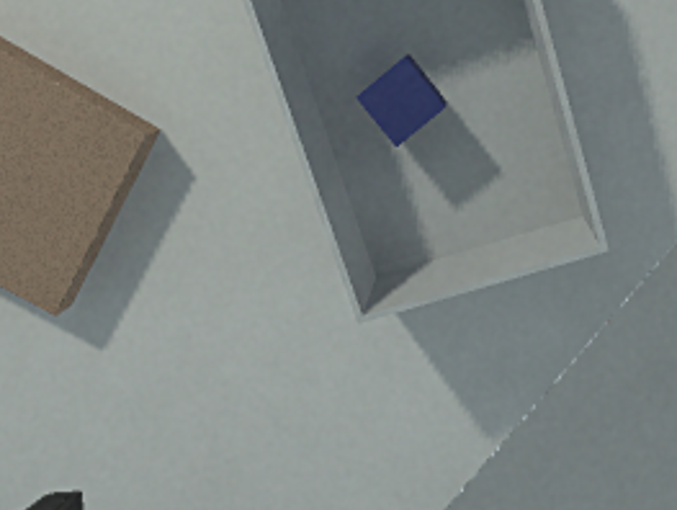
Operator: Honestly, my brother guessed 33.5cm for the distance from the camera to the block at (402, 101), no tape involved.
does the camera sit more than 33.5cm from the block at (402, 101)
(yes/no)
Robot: Yes.
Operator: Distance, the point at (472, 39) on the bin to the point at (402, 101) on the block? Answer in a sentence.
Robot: Between the point at (472, 39) on the bin and the point at (402, 101) on the block, the distance is 5.4cm.
